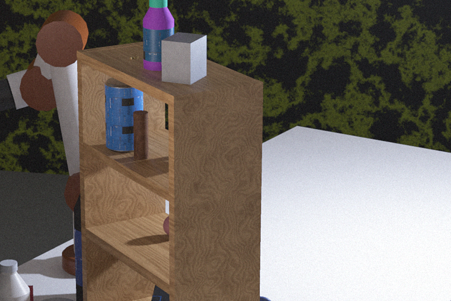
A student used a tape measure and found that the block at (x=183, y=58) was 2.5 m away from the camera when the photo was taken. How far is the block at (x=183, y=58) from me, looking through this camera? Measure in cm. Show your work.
Depth = 250.0 cm (from the question)
There's nothing to calculate: the depth is 250.0 cm.
